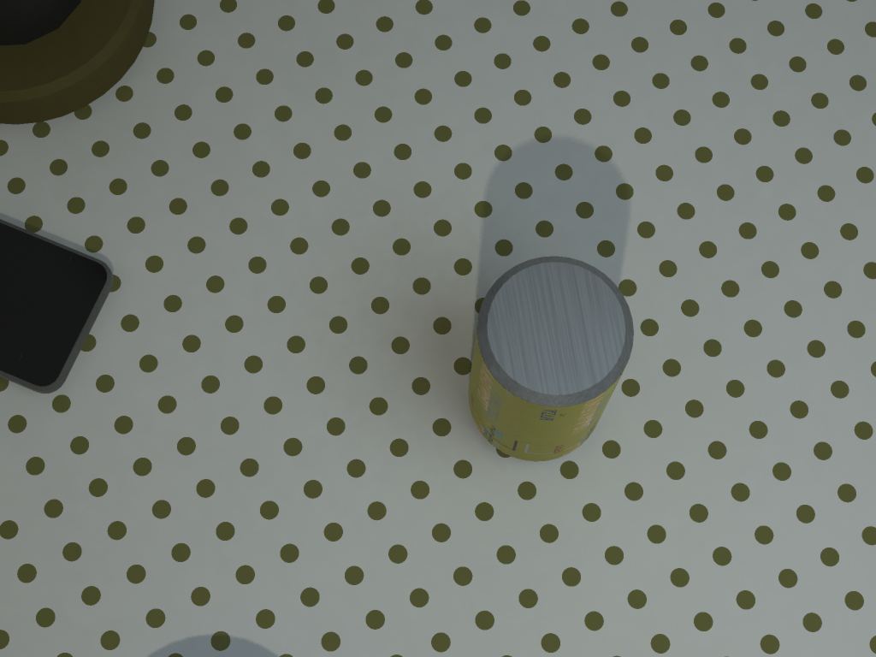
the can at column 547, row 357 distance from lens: 25.7 inches
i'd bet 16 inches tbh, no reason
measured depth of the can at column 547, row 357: 25.7 inches
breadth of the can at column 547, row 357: 2.5 inches
